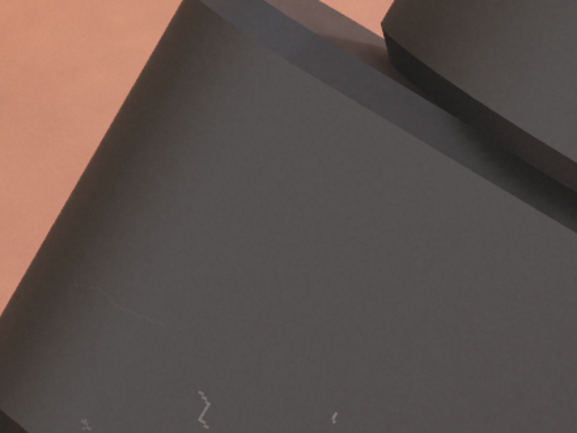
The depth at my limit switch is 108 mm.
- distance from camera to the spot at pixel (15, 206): 877 mm.
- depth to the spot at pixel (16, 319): 262 mm.
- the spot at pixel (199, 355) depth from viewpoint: 253 mm.
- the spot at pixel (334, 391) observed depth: 252 mm.
